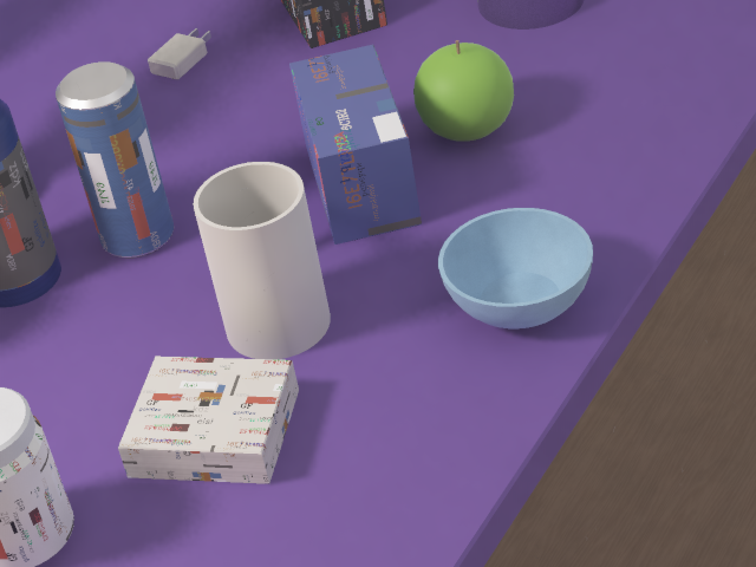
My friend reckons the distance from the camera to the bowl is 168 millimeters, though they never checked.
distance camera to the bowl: 1166 millimeters
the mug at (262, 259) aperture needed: 67 millimeters
